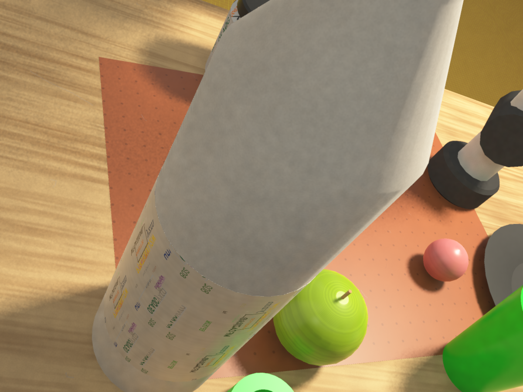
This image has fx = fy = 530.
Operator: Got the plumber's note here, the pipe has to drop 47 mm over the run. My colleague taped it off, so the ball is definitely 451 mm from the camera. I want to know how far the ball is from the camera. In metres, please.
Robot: 0.451
